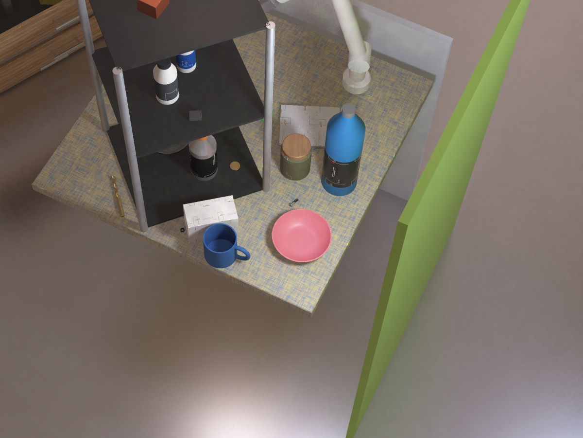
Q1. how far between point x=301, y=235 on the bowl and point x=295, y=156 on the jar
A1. 0.19 meters

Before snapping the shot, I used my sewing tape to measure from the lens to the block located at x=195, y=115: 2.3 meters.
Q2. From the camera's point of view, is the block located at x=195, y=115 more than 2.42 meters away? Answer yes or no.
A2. no

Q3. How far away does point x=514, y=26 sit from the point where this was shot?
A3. 2.28 meters

